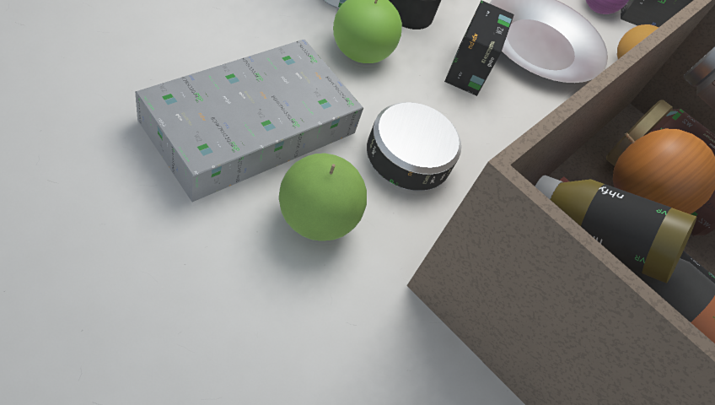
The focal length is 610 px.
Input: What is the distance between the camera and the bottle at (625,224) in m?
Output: 0.386m.
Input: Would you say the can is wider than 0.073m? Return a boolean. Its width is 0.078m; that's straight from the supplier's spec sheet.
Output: True.
